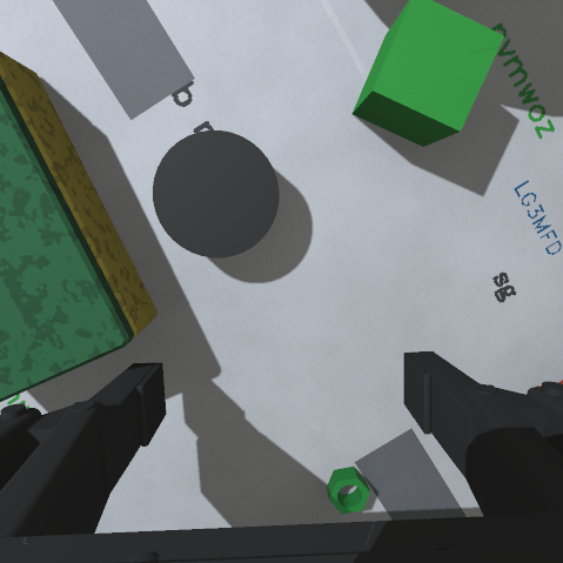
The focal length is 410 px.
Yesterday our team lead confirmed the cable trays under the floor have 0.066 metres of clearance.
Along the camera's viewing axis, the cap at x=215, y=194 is 0.117 metres out.
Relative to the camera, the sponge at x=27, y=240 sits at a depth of 0.103 metres.
